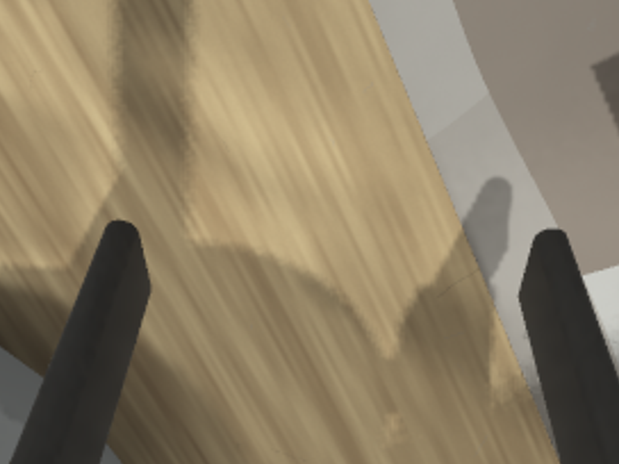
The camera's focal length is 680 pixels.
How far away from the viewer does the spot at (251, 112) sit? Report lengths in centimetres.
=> 15.8 centimetres
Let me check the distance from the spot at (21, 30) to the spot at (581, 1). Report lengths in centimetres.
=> 12.5 centimetres
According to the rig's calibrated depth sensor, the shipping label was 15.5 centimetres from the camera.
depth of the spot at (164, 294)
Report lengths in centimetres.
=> 18.3 centimetres
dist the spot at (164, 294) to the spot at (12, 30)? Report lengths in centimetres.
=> 7.5 centimetres
